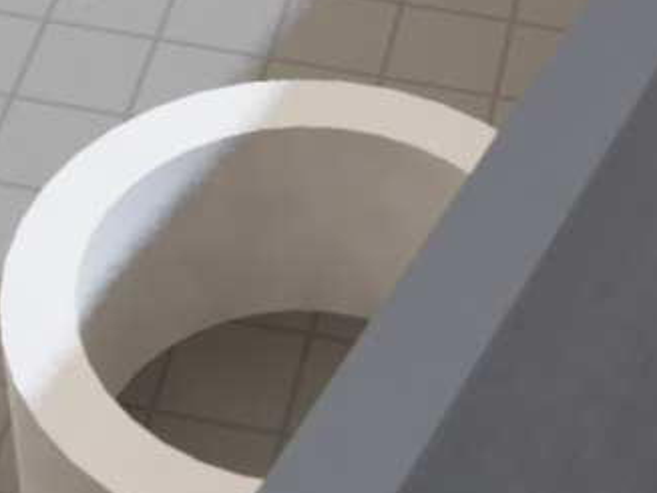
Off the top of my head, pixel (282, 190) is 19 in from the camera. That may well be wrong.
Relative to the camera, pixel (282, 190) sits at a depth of 15 in.
